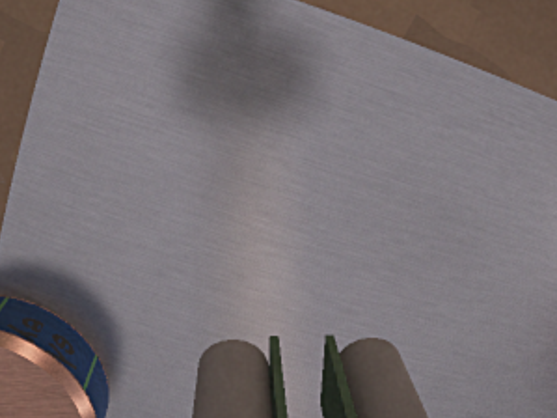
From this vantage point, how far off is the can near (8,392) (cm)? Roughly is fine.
22 cm

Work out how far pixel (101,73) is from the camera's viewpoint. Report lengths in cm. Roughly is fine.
21 cm

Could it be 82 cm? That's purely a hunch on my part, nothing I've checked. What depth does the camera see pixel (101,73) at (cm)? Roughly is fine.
21 cm

